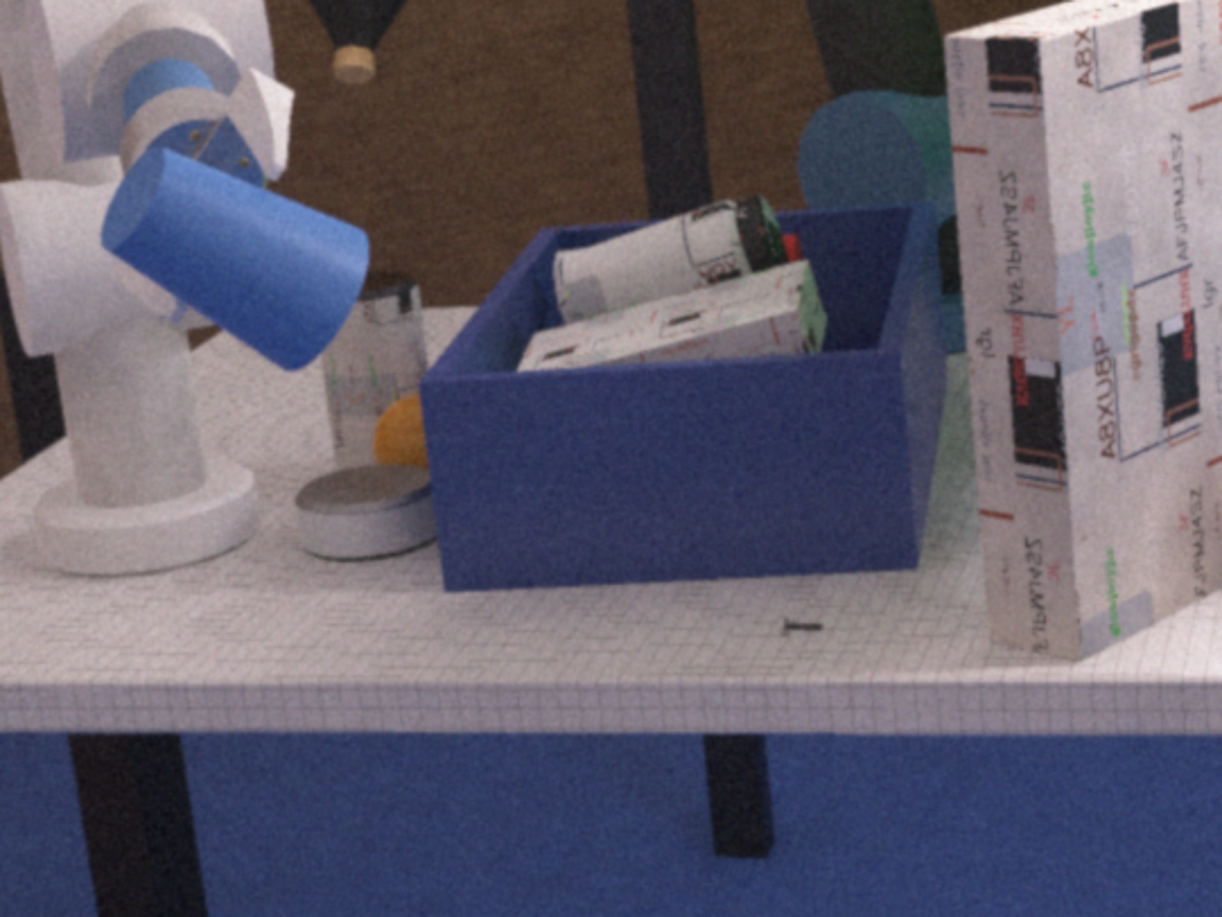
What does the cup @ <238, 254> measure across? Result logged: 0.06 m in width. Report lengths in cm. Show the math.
Actual size ≈ 6.0 cm, as given
So the width is 6.0 cm.
